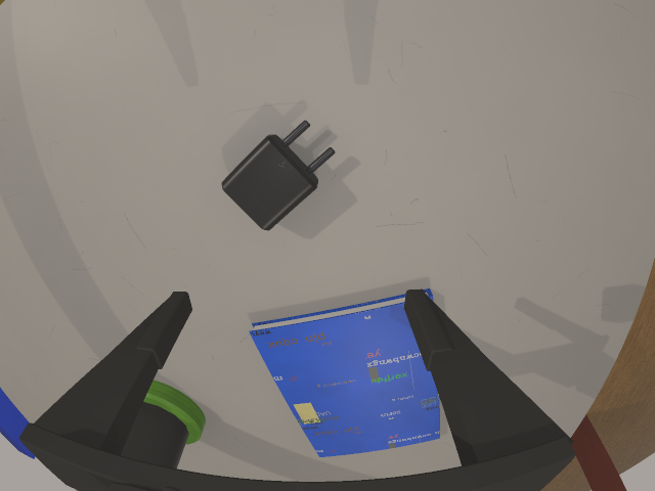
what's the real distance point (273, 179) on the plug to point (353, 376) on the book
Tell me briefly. Around 15.6 centimetres, point to point.
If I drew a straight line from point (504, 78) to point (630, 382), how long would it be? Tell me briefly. Close to 241.4 centimetres.
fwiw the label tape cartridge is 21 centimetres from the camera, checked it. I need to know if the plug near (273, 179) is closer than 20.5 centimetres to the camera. yes
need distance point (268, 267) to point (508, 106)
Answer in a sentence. I get 17.6 centimetres.
